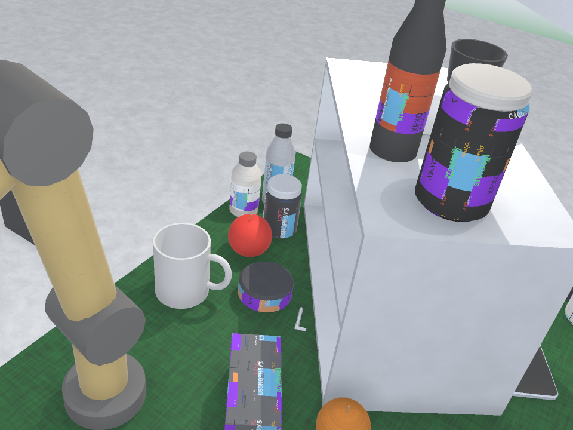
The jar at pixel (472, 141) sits 57.8 cm from the camera.
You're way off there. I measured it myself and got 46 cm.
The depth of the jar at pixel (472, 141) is 46 cm.
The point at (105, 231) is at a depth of 193.6 cm.
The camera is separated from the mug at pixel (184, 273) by 68.2 cm.
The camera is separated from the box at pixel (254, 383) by 57.5 cm.
